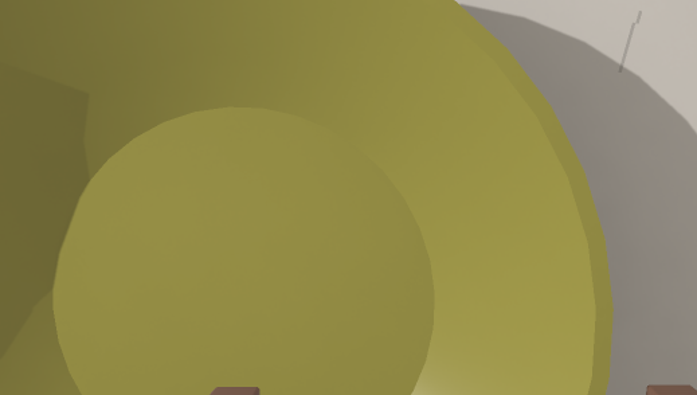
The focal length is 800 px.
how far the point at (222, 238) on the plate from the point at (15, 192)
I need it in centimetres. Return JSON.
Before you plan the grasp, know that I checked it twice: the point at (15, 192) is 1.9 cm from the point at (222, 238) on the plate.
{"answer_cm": 1.9}
